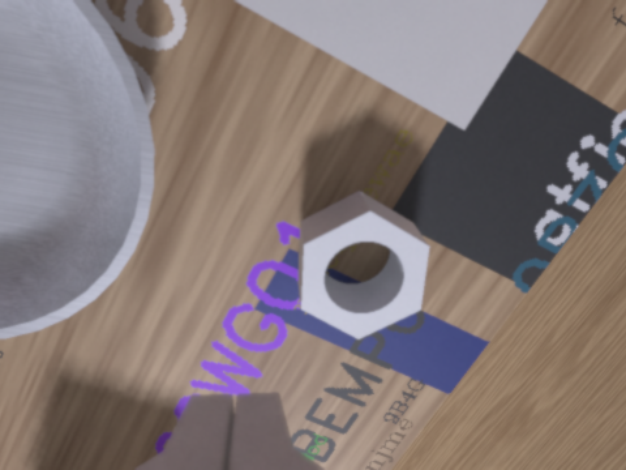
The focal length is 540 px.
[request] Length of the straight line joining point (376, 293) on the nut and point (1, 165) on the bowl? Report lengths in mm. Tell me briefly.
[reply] I get 105 millimeters.
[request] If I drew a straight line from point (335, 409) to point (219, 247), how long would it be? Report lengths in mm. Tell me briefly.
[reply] About 68 millimeters, straight-line.
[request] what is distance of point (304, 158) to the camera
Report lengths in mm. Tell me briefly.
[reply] Somewhere near 145 millimeters.
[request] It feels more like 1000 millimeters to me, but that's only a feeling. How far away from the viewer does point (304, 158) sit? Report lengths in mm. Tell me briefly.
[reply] I'd estimate 145 millimeters.
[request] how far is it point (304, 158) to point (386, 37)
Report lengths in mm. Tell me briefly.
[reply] My estimate is 37 millimeters.
